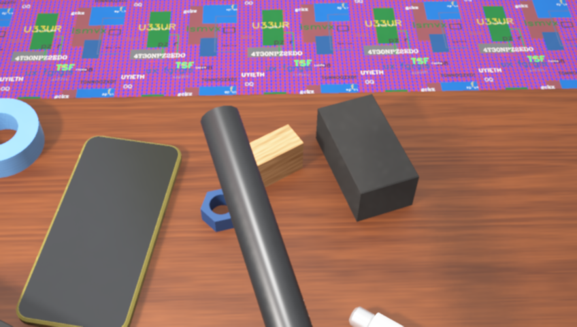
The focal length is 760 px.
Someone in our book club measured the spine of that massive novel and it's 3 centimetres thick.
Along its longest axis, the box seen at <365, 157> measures 8.7 centimetres.
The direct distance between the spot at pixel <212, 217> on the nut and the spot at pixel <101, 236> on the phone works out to 7.6 centimetres.
